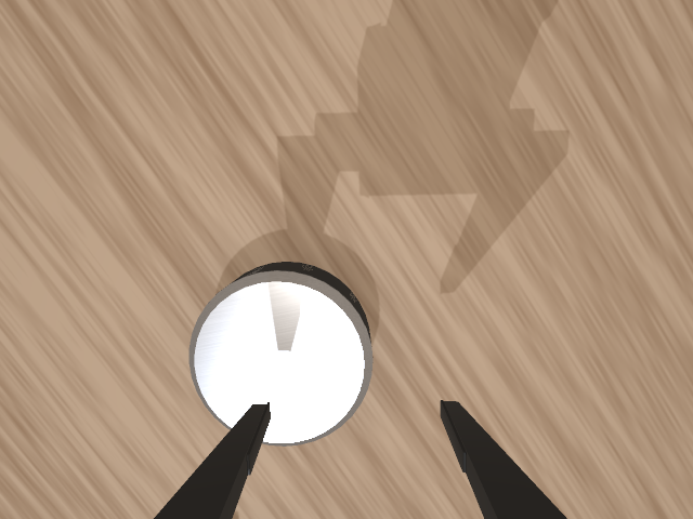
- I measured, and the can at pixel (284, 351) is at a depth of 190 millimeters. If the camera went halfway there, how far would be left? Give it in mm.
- 95 millimeters
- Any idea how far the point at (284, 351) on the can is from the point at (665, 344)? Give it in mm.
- 197 millimeters
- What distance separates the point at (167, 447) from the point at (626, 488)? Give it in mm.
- 254 millimeters
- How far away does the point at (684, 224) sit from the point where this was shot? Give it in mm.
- 213 millimeters
